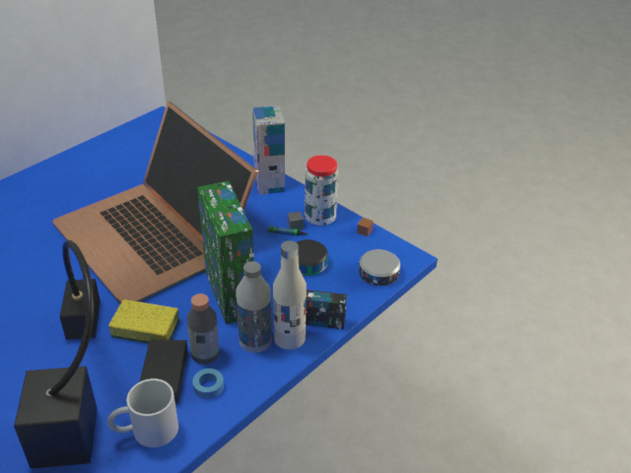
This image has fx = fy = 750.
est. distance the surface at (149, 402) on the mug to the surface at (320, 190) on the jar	0.6 metres
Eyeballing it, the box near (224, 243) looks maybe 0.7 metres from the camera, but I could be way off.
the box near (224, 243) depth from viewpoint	1.3 metres
